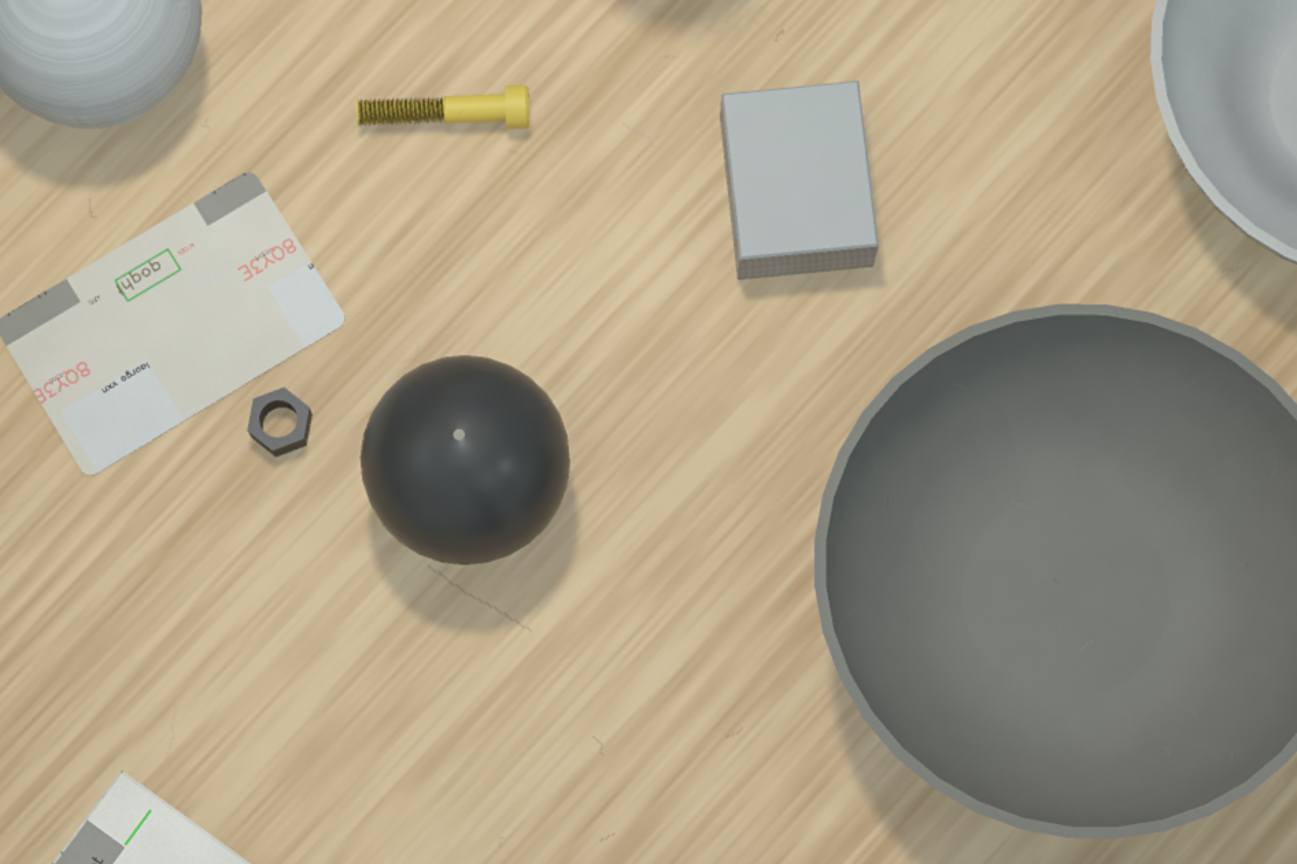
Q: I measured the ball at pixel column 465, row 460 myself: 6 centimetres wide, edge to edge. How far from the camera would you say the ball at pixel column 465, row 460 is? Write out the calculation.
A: Physical span ≈ 6.0 cm (your figure)
Opposite edges: (361, 460), (569, 460)
Span in the image = 569 - 361 = 208 px
Focal length ≈ 2960 px
Depth = focal length · physical span / span in the image = 2960 · 6.0 / 208 = 85.4 cm
